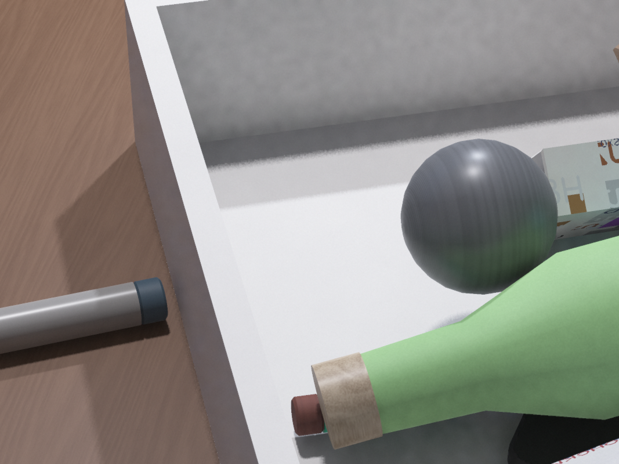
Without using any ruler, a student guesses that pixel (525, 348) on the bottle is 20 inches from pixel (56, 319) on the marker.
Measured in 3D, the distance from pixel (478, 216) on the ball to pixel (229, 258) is 3 inches.
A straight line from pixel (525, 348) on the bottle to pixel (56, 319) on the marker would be 7 inches long.
